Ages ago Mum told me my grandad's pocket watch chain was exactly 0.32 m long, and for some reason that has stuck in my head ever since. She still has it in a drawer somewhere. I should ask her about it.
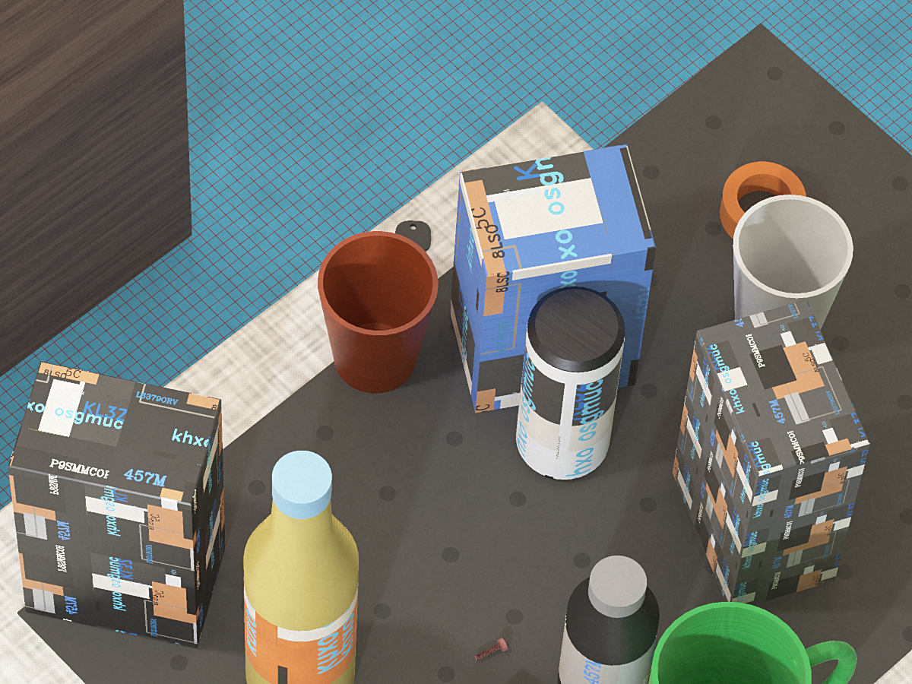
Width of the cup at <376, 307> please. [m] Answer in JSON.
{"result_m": 0.06}
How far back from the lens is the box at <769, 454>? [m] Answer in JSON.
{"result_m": 2.21}
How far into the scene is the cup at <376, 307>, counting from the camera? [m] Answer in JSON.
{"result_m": 2.41}
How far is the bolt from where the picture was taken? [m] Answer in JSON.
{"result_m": 2.32}
